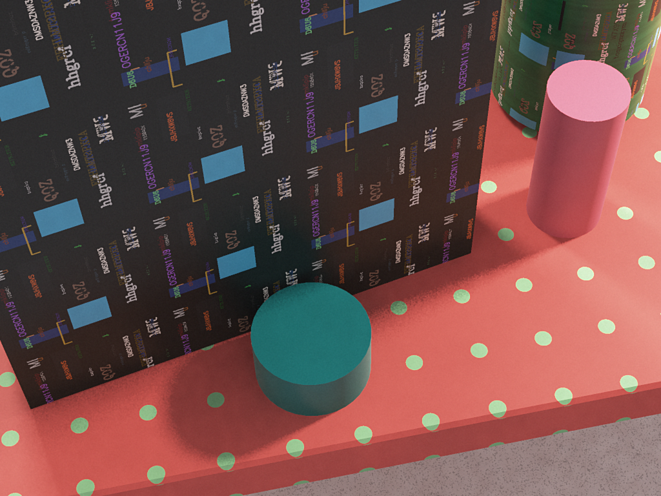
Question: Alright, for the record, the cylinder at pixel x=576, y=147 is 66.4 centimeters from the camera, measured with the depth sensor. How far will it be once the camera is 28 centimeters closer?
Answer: 38.4 centimeters

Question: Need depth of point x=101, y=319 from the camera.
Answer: 63 centimeters

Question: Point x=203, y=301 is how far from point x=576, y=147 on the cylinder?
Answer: 21.4 centimeters

